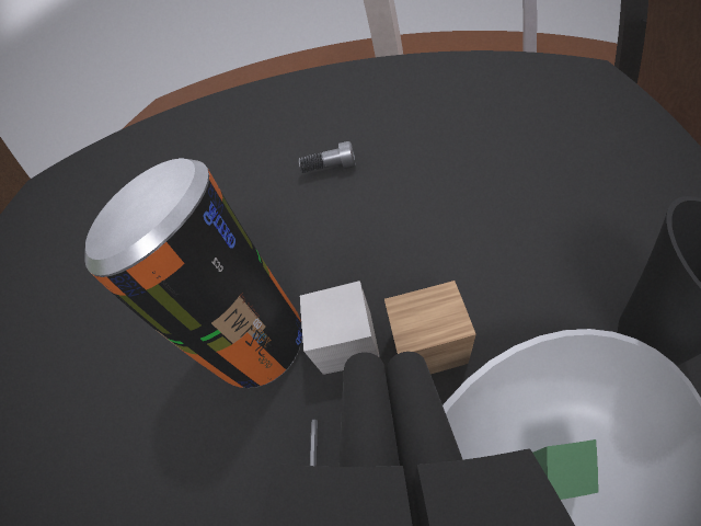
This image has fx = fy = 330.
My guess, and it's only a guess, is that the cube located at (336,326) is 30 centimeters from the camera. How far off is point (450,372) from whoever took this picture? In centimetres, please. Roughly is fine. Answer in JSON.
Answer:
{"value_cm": 17}
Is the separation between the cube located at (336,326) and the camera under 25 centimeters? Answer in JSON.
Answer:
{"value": true}
